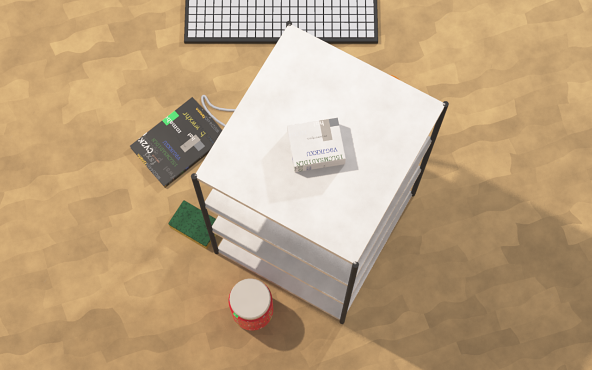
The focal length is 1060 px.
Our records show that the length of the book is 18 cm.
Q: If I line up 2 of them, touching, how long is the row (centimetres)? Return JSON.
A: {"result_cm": 36}
